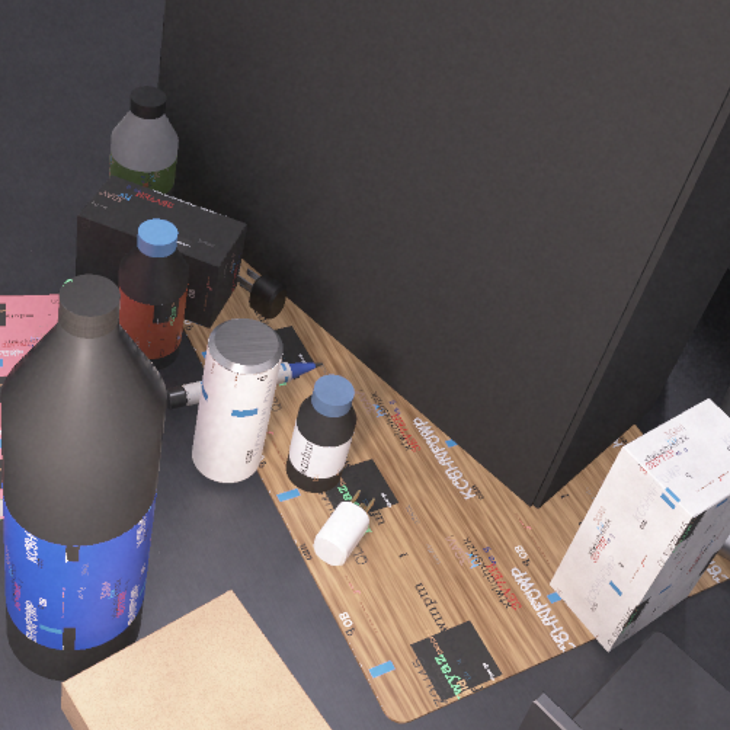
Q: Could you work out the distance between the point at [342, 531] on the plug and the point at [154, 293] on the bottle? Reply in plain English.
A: The vector from the point at [342, 531] on the plug to the point at [154, 293] on the bottle has a length of 0.232 m.
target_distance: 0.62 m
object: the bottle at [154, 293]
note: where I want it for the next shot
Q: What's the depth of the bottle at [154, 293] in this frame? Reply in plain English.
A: Measured from the camera, the bottle at [154, 293] is 0.905 m away.
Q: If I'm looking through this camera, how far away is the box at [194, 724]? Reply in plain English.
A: The camera is separated from the box at [194, 724] by 0.746 m.
